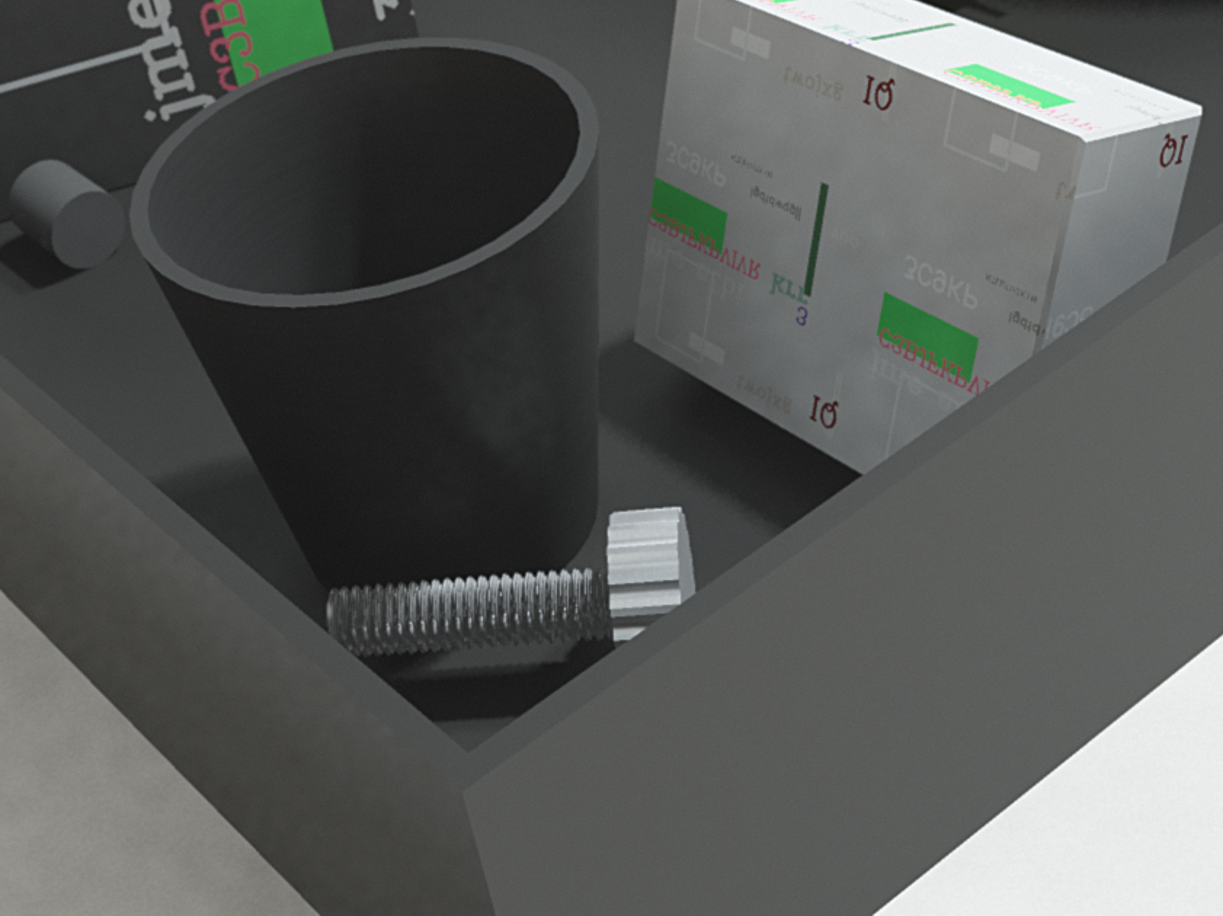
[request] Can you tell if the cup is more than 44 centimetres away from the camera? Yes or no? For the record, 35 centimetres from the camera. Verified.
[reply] no
